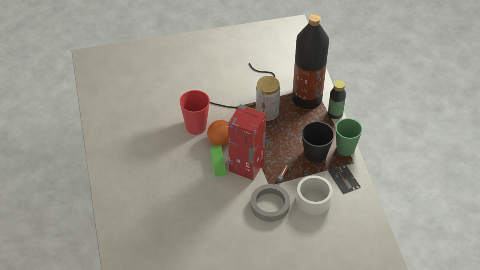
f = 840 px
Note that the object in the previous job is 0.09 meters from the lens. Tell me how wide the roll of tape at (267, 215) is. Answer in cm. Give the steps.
Depth: about 215.9 cm
Opposite edges: (250, 202), (289, 202)
Size in the image = 289 - 250 = 39 px
Actual size = depth * size in the image / focal length = 215.9 * 39 / 840 = 10.0 cm
